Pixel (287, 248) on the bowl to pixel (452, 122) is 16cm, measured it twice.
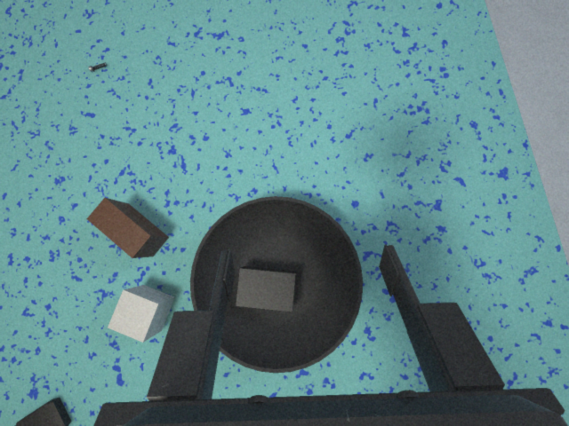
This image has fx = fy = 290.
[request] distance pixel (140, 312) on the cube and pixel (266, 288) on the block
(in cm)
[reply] It comes to 8.4 cm.
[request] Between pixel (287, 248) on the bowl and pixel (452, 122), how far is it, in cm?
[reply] Straight line: 16 cm.
